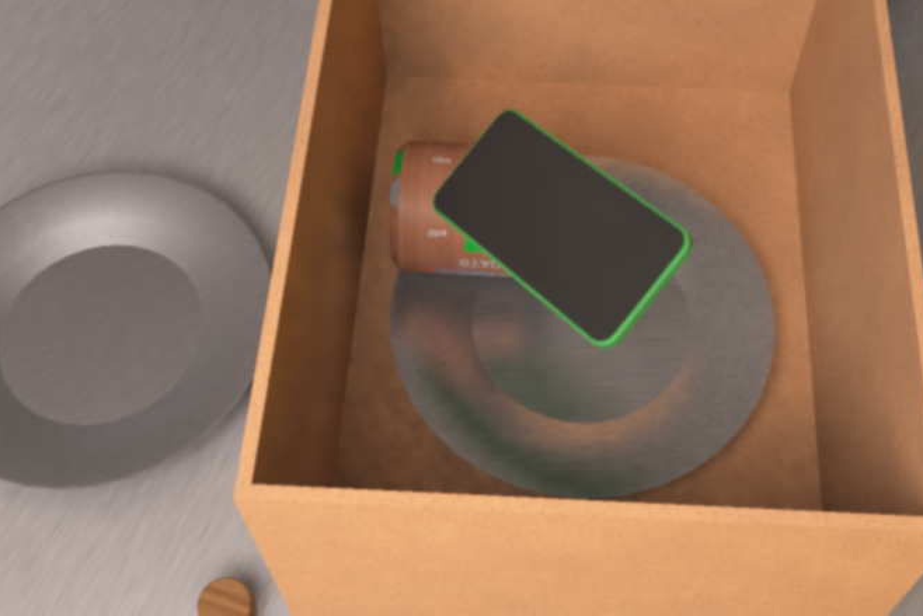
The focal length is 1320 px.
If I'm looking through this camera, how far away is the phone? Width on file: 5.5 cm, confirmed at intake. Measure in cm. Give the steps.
True size = 5.5 cm (given)
Endpoints: (517, 280), (604, 171)
Size in the image = √((604 − 517)² + (280 − 171)²) = 139 px
Distance = focal length × true size ÷ size in the image = 1320 × 5.5 ÷ 139 = 52.2 cm
